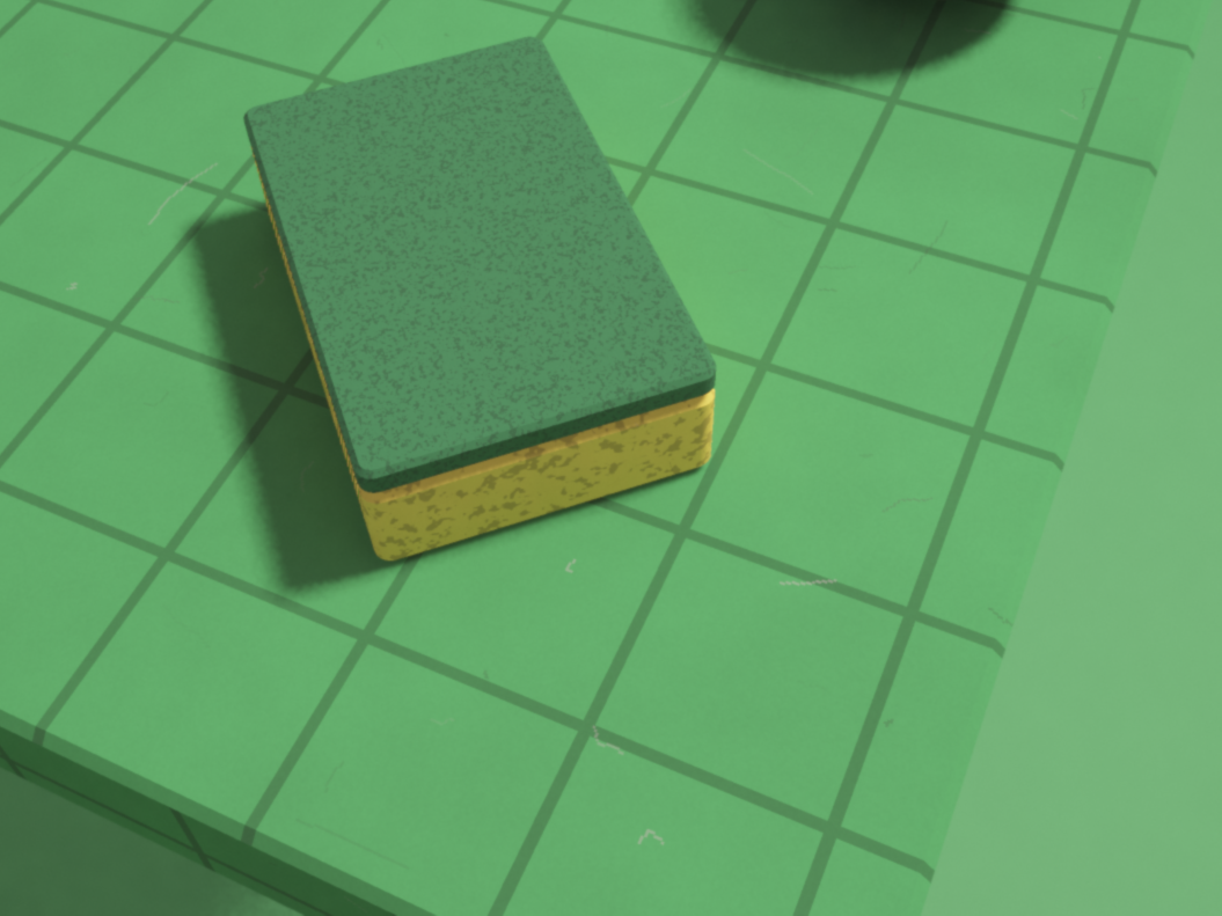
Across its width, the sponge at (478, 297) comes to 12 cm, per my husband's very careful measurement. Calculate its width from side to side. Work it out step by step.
Physical size: about 12.0 cm (your figure)
There's nothing to calculate: the width is 12.0 cm.
